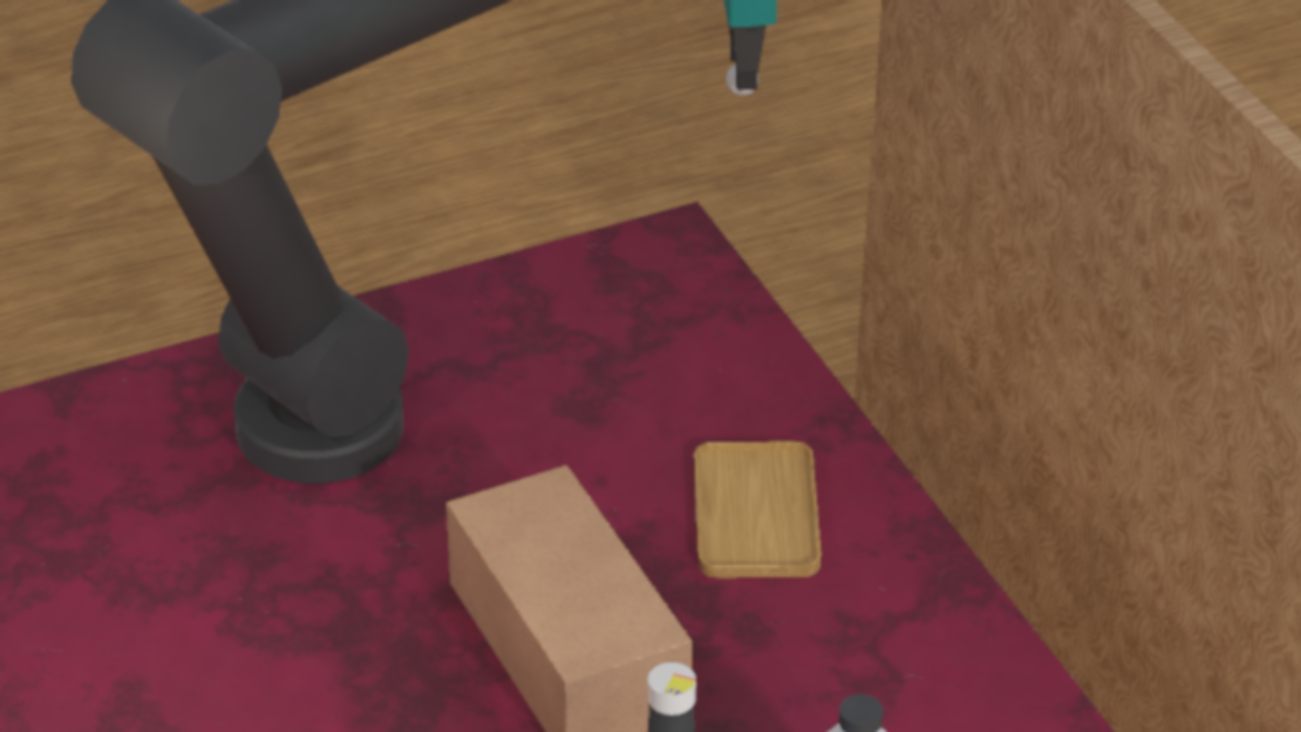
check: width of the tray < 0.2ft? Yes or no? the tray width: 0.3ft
no
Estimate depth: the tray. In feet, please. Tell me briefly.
8.2ft from the camera.
